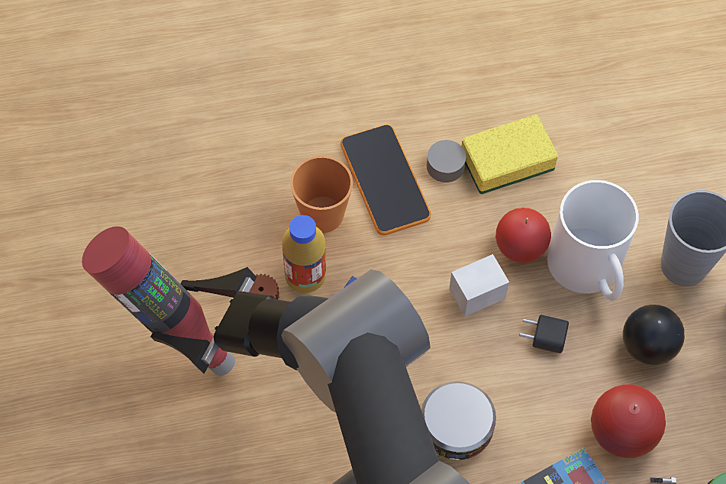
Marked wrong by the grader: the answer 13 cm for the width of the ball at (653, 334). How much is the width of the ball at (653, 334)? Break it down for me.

Depth ≈ 161.3 cm
Opposite edges: (623, 335), (684, 335)
Size in the image = 684 - 623 = 61 px
Focal length ≈ 1420 px
Real size = depth × size in the image / focal length = 161.3 × 61 / 1420 = 6.9 cm
